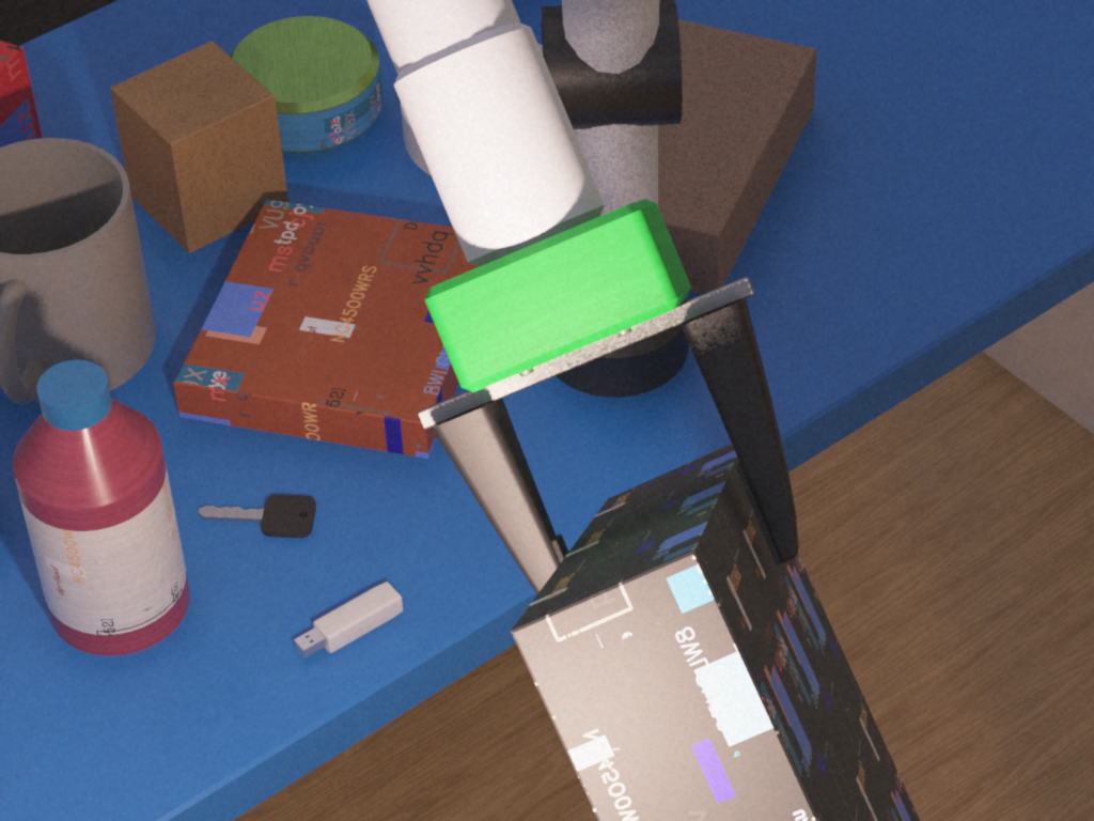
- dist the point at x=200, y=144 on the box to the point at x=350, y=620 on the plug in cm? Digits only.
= 29.3
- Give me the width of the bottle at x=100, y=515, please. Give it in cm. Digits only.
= 6.4
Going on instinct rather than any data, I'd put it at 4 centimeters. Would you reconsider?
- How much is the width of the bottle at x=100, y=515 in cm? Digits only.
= 6.4
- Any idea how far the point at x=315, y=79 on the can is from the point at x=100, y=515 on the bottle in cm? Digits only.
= 38.2
